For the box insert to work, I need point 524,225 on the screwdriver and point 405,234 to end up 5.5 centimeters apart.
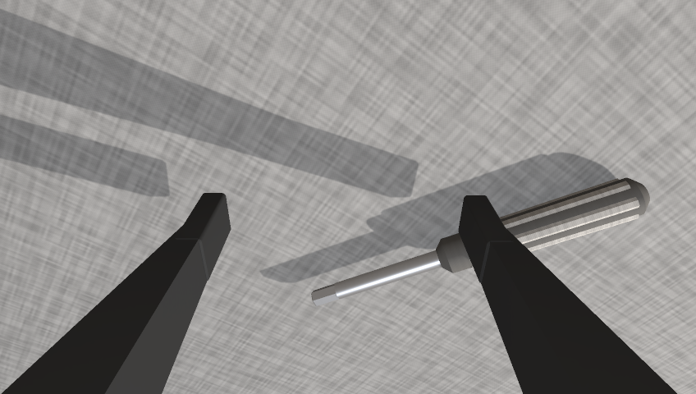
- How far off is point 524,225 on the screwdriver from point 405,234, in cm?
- 4.1 centimeters
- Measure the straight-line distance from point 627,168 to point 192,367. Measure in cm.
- 19.7 centimeters
